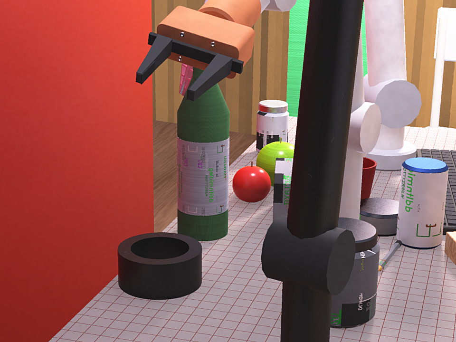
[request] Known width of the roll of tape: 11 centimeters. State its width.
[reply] 11 centimeters.
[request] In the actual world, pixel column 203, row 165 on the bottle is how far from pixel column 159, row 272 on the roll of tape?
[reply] Approximately 22.6 centimeters.
